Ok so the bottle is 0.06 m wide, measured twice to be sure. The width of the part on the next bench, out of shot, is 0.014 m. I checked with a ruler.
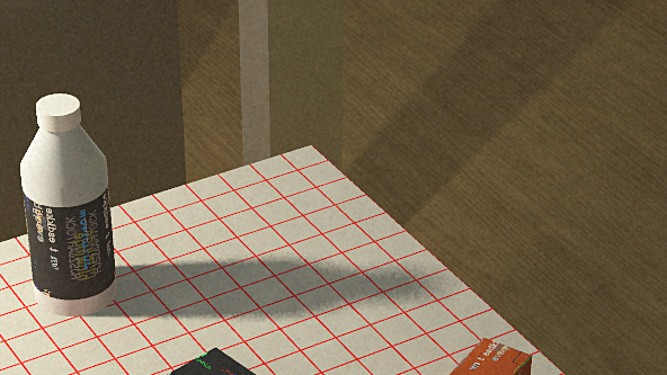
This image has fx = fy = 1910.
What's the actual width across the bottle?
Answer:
0.06 m
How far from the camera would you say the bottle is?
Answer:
~1.34 m
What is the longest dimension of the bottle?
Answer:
~0.17 m
